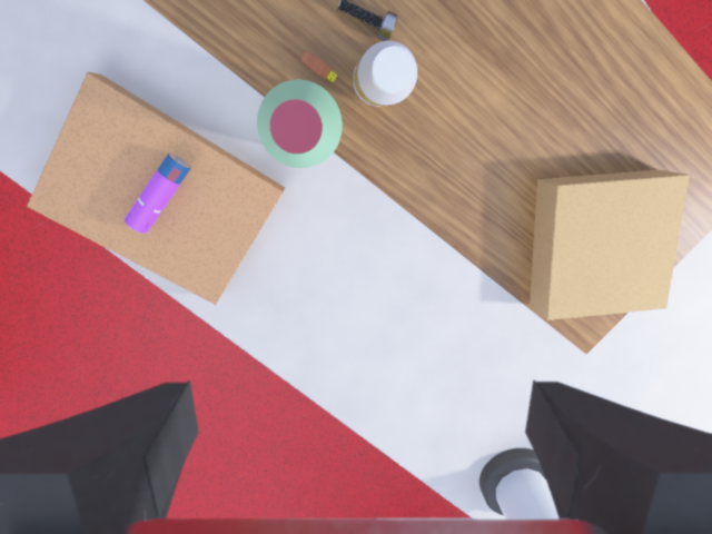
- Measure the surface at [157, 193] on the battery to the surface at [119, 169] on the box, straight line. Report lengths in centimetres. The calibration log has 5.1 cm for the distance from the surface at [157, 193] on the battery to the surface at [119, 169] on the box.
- 5.1 cm.
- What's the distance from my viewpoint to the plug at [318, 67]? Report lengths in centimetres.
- Around 44.3 cm.
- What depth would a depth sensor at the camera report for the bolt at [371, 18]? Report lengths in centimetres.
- Around 42.4 cm.
